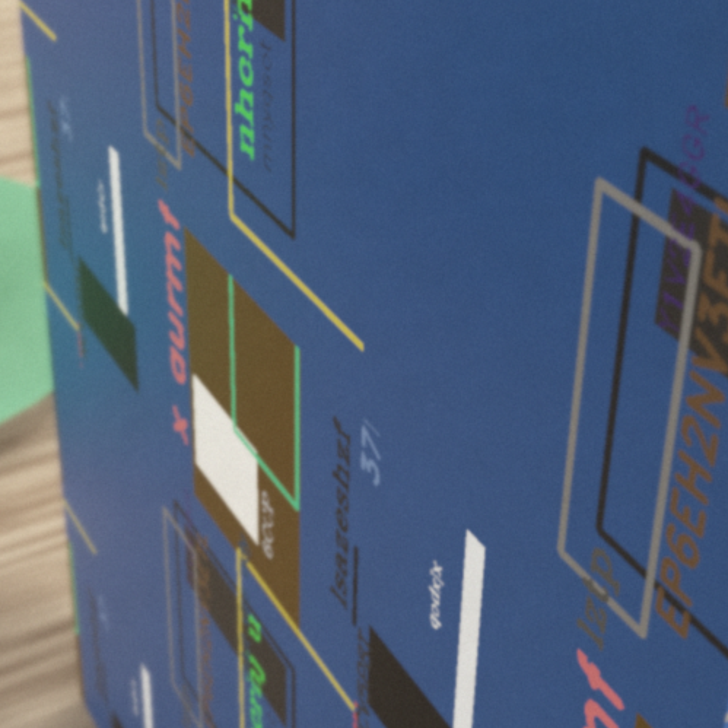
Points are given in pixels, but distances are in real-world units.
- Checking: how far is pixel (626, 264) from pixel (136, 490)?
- 16.7 cm.
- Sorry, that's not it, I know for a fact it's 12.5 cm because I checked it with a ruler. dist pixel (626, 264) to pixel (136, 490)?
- 12.5 cm.
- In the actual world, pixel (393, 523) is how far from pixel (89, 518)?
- 10.8 cm.
